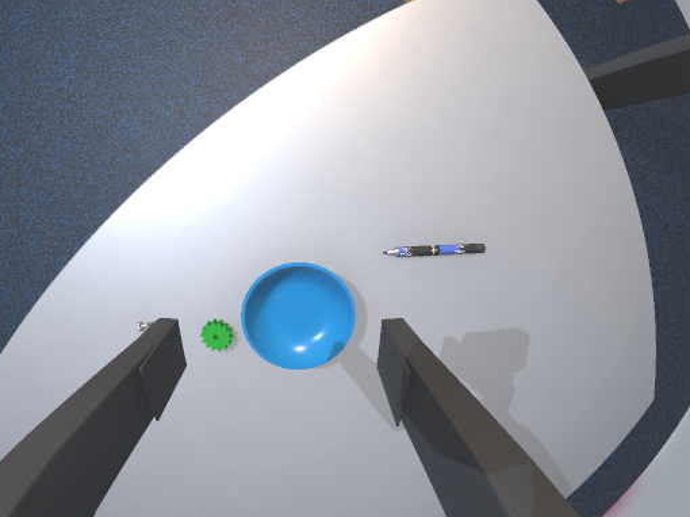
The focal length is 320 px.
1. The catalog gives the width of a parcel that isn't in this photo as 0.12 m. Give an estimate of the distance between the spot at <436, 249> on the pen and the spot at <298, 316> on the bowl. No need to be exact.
0.14 m
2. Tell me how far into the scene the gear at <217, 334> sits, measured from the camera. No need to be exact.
0.27 m
